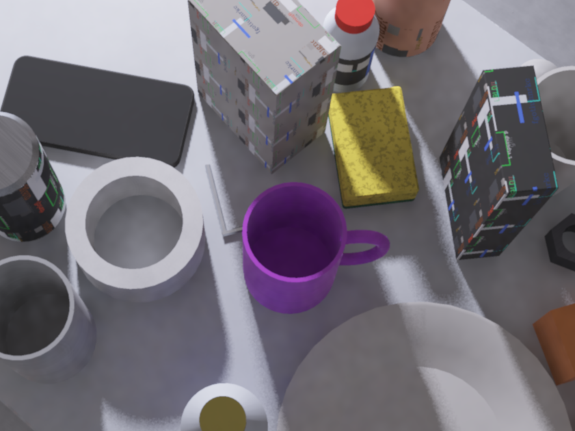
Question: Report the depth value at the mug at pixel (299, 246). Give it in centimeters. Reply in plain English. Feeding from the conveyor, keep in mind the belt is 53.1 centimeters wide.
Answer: Somewhere near 84.7 centimeters.

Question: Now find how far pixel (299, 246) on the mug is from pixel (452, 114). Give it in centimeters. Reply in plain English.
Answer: Around 17.7 centimeters.

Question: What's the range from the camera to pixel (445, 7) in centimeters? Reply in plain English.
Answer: Around 84 centimeters.

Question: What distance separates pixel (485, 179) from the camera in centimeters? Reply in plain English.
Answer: Around 73.7 centimeters.

